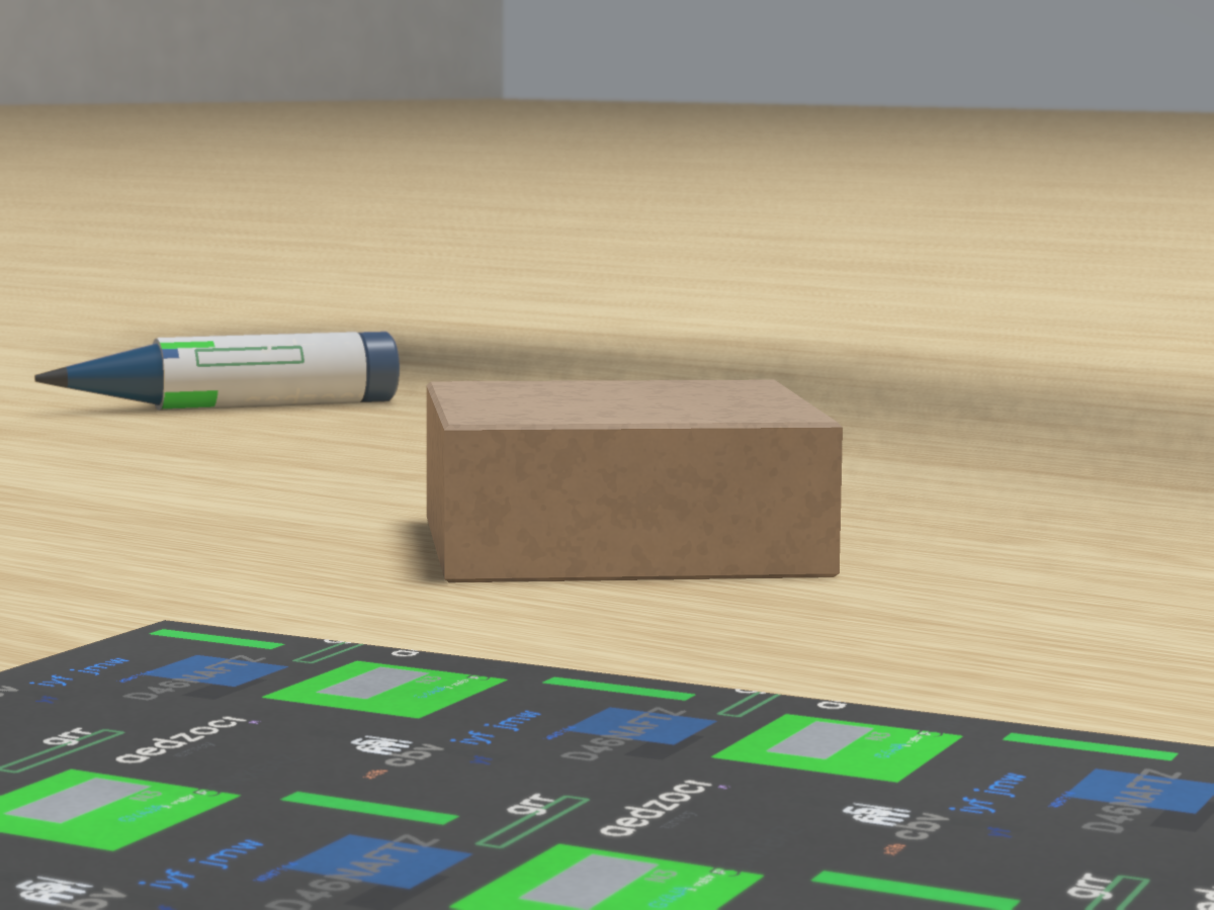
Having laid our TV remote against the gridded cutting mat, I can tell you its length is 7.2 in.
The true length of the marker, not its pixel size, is 3.5 in.
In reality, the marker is 0.7 in wide.
